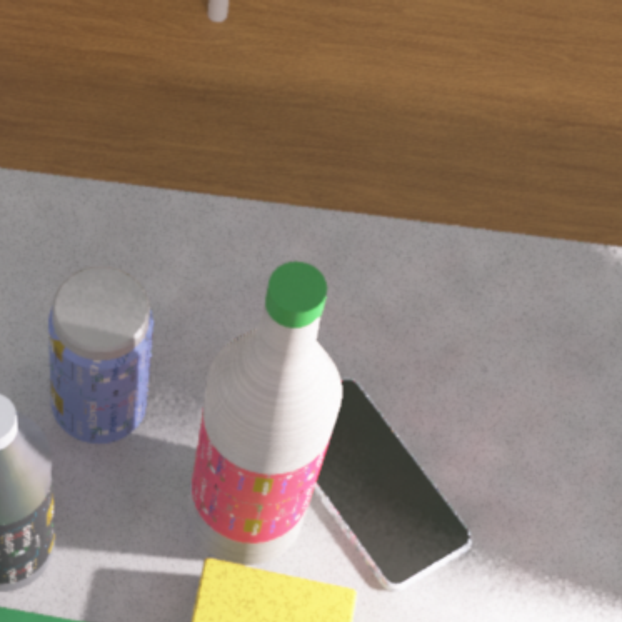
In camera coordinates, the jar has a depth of 40.8in.
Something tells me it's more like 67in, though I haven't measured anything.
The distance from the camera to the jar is 40.8in.
